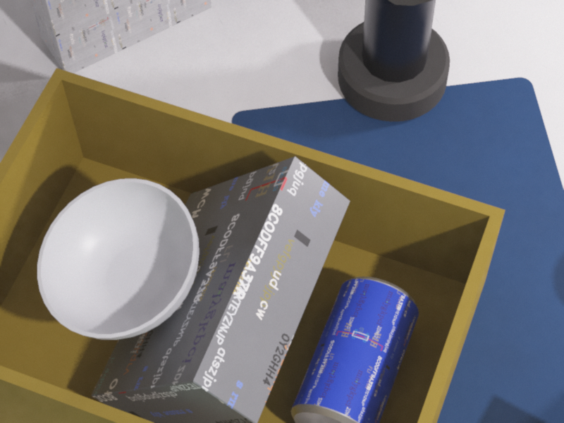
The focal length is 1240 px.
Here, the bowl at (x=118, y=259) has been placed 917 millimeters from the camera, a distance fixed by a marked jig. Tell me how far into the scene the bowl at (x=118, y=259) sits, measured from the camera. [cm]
91.7 cm.

